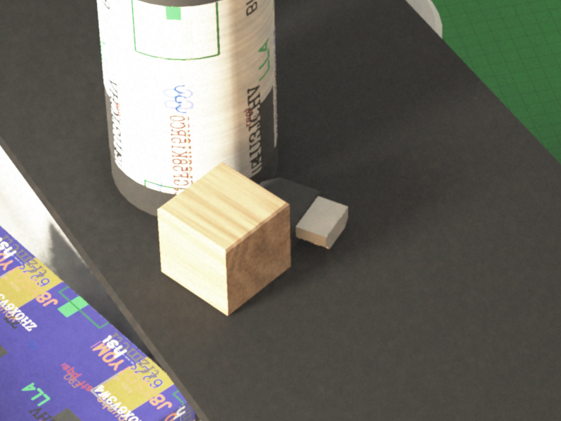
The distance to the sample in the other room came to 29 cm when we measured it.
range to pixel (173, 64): 101.3 cm.
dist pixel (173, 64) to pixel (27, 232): 26.5 cm.
